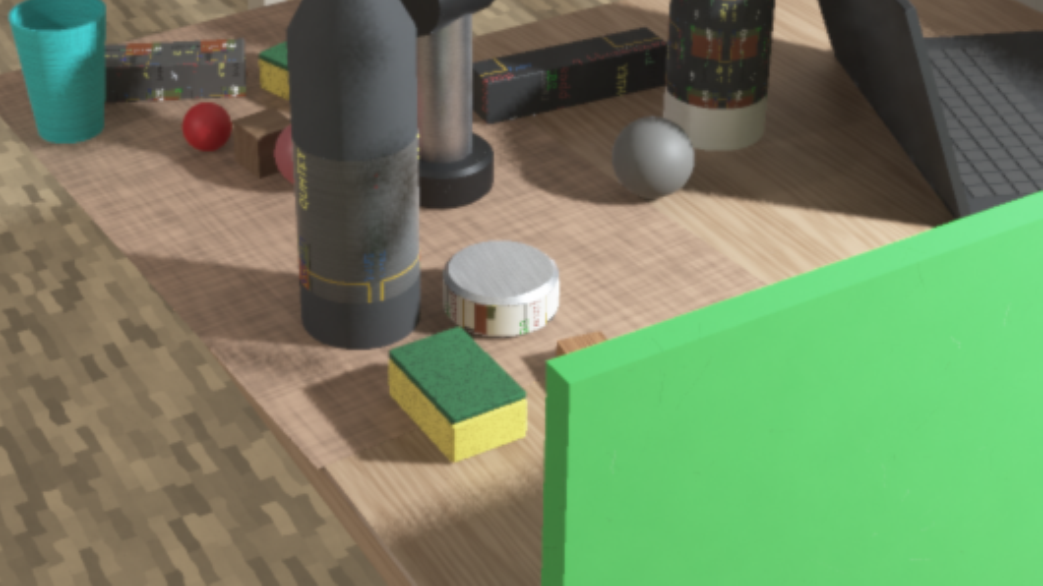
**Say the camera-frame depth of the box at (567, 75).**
approx. 1.59 m

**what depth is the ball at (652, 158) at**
approx. 1.42 m

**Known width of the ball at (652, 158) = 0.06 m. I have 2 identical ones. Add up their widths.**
0.12 m

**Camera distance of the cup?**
approx. 1.42 m

